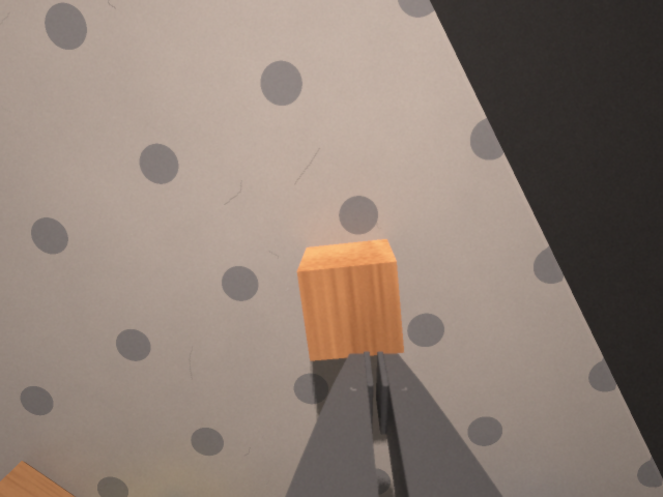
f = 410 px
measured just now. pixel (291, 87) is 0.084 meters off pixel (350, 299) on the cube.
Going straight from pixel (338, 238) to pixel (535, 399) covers 0.117 meters.
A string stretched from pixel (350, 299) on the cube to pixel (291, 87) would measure 0.084 meters.
